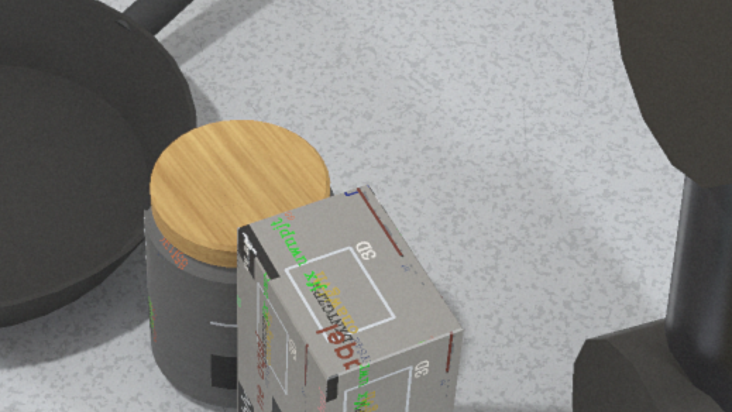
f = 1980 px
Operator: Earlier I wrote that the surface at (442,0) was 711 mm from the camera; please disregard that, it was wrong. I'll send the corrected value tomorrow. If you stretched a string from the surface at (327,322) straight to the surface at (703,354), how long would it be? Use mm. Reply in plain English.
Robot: They're about 152 mm apart.
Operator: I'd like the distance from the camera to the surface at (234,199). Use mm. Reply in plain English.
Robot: 905 mm from the camera.
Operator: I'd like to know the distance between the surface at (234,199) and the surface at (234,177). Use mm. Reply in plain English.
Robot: About 14 mm, straight-line.
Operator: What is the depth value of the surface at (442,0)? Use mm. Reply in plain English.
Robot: That's 1180 mm.
